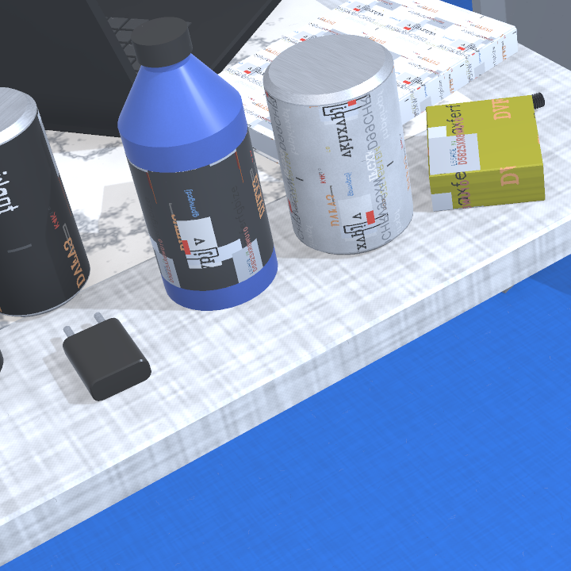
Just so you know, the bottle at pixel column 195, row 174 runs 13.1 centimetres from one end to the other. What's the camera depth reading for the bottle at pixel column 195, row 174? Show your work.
Actual size = 13.1 cm (your figure)
Opposite edges: (153, 20), (234, 305)
Size in pixels = √((234 - 153)² + (305 - 20)²) = 296 px
Focal length ≈ 1320 px
Depth = focal length × actual size / size in pixels = 1320 × 13.1 / 296 = 58.4 cm
